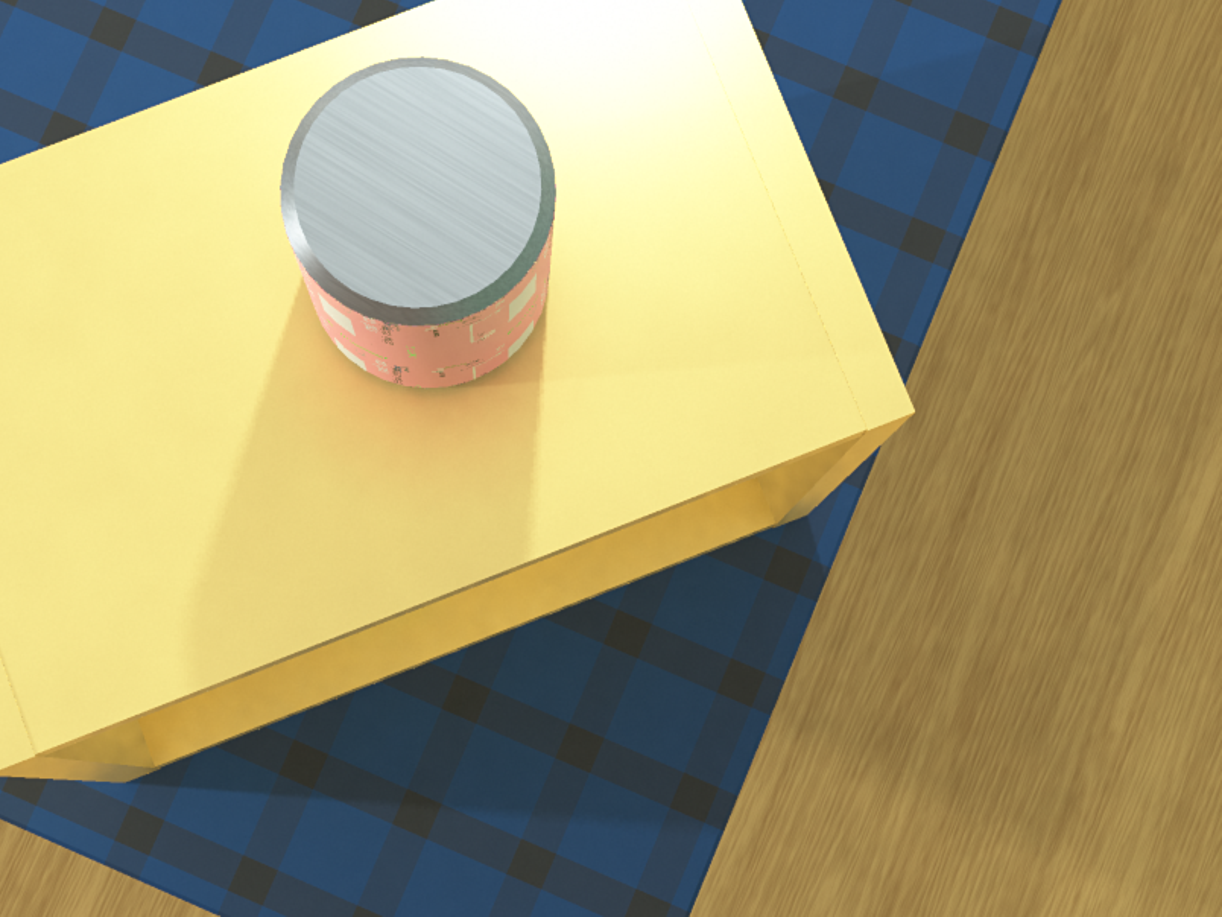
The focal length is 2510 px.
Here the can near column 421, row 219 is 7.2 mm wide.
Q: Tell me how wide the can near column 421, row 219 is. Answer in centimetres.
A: Roughly 7.2 centimeters. The 7.2 mm figure must have the wrong number or unit.
